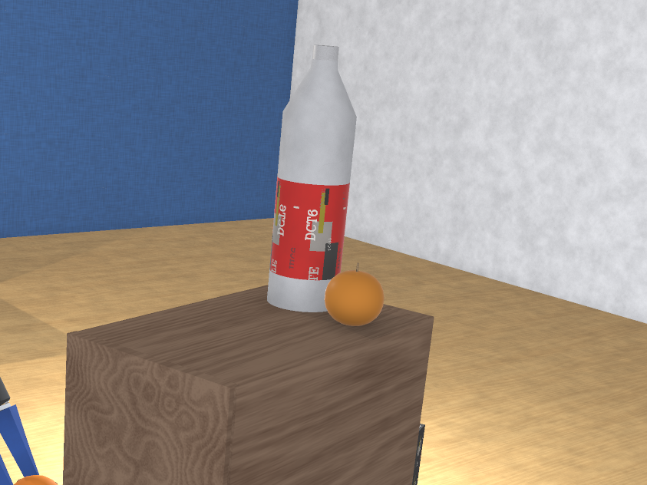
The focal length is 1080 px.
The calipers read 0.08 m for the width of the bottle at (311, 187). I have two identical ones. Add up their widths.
It works out to 0.16 m.
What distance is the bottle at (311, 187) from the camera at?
The depth is 1.19 m.
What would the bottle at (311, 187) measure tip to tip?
0.29 m end to end.
